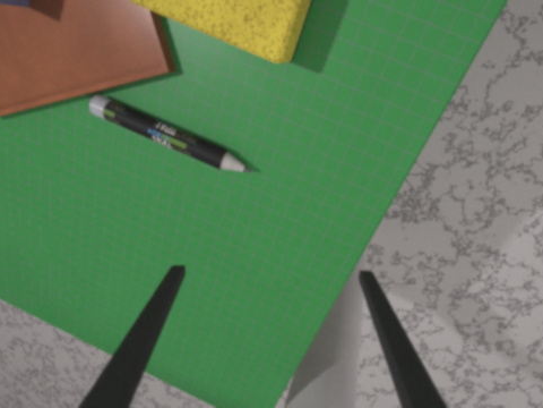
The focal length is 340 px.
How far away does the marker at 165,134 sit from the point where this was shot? Depth: 264mm.
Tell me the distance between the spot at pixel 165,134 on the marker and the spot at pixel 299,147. Around 103mm.
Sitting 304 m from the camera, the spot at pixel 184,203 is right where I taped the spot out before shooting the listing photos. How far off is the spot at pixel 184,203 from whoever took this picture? That 304 m doesn't fit this picture. I'd estimate 304mm.
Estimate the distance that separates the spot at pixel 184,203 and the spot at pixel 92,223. Roughly 114mm.
